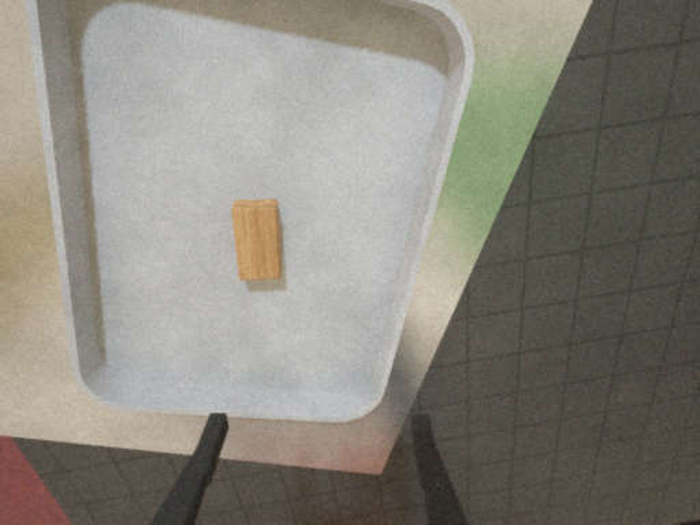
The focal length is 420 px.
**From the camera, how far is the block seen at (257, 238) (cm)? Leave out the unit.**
27.1

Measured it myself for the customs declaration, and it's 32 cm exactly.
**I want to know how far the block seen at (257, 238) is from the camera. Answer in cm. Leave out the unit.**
32

